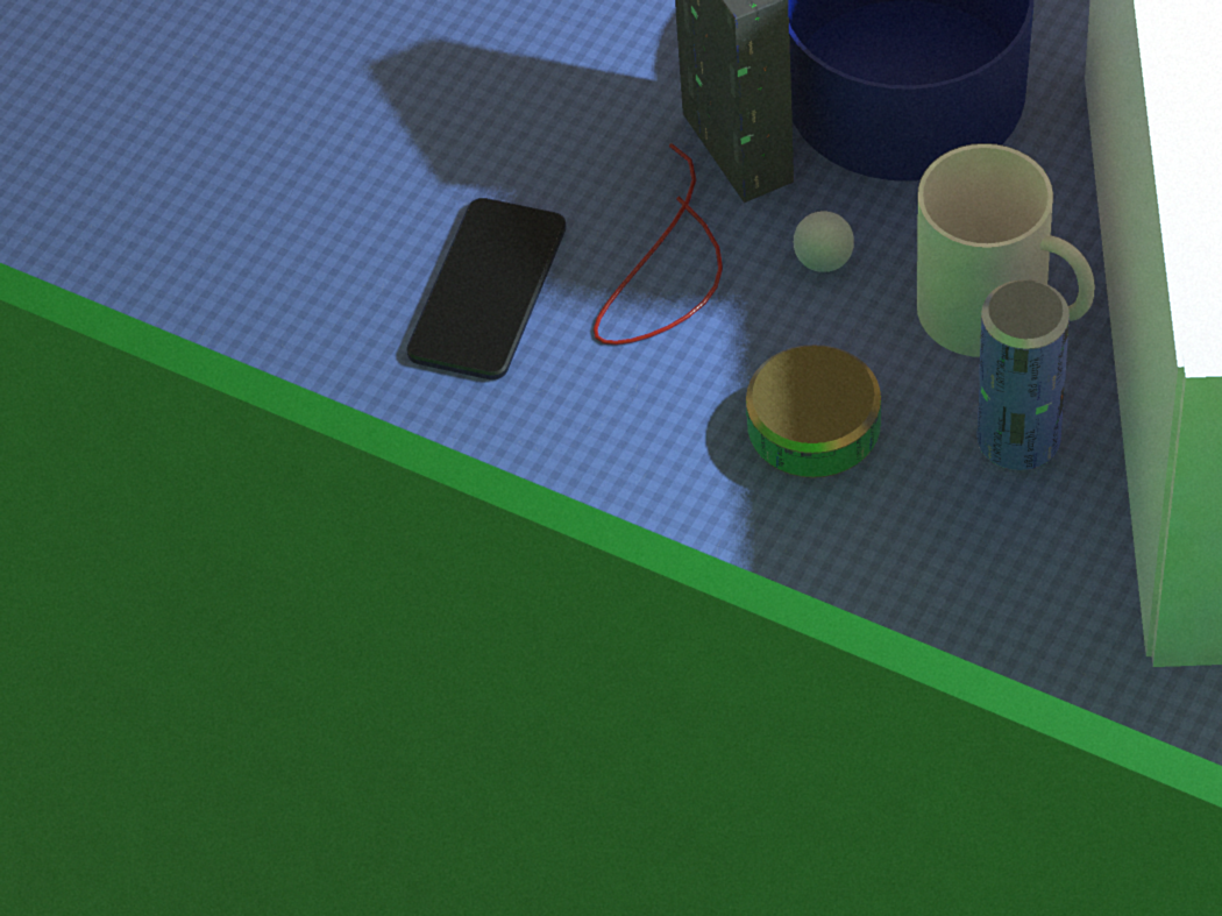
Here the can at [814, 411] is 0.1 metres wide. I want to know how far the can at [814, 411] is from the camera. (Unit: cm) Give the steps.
True span = 10.0 cm (your figure)
Edges: (746, 410), (880, 410)
Span in pixels = 880 - 746 = 134 px
Focal length ≈ 3530 px
Distance = focal length · true span / span in pixels = 3530 · 10.0 / 134 = 263.4 cm
